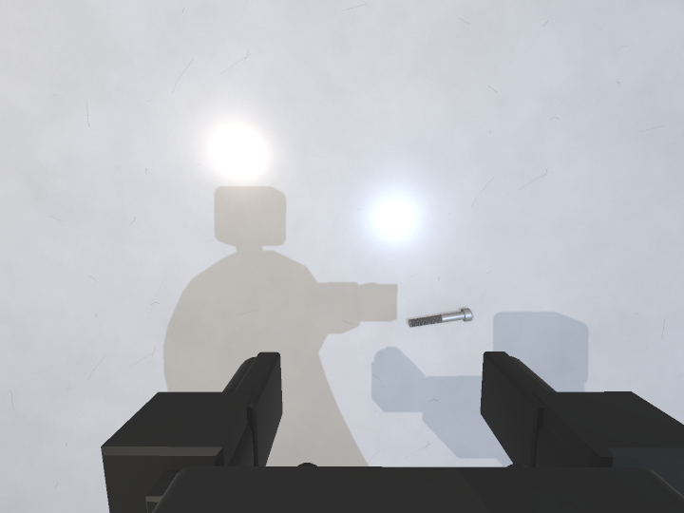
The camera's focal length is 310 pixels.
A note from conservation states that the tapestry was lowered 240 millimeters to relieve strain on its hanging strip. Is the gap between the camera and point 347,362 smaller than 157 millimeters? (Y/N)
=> N
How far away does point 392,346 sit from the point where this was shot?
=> Approximately 235 millimeters.
